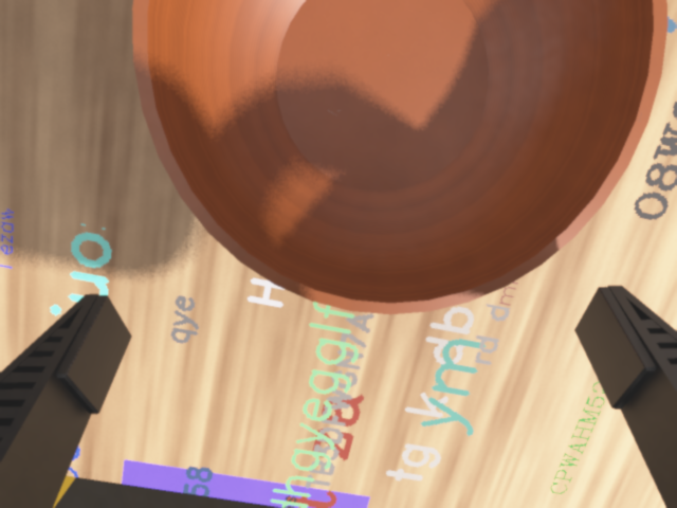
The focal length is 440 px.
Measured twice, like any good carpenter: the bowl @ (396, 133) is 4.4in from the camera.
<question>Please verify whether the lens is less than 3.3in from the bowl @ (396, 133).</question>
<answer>No</answer>
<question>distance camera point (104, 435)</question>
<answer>5.4in</answer>
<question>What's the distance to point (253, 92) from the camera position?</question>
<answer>4.1in</answer>
